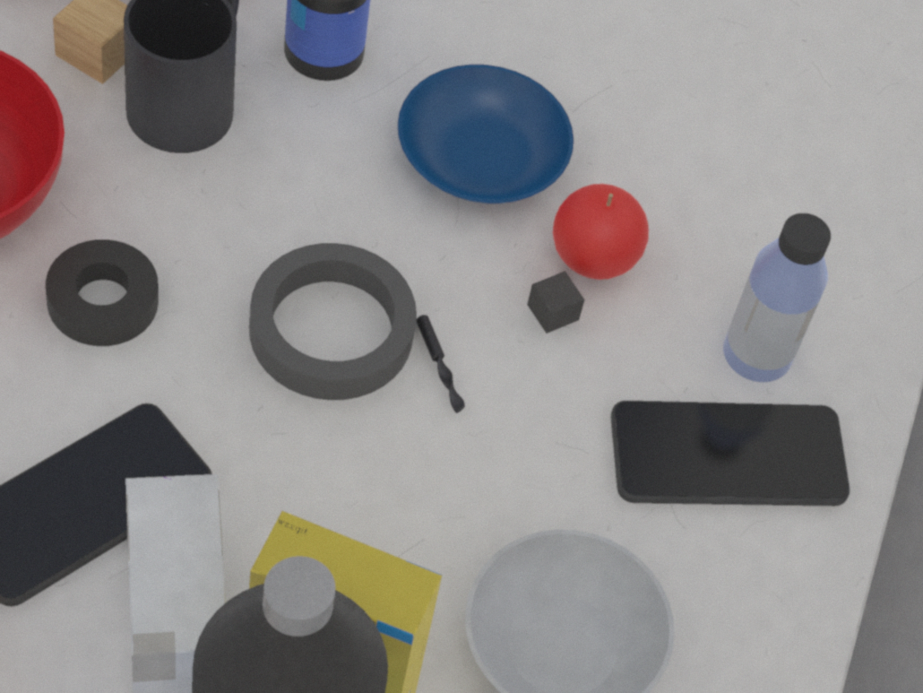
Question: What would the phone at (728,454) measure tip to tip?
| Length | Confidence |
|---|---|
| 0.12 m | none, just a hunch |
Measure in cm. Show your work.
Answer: Distance ≈ 134.6 cm
Endpoints: (614, 451), (844, 454)
Span in the image = sqrt((844 - 614)^2 + (454 - 451)^2) = 230 px
Focal length ≈ 2140 px
Real span = distance * span in the image / focal length = 134.6 * 230 / 2140 = 14.5 cm
